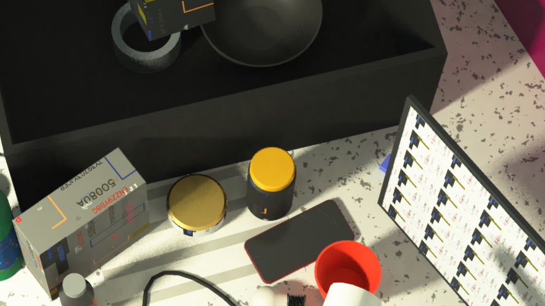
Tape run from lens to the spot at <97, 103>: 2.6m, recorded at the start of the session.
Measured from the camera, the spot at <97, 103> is 2.6m away.
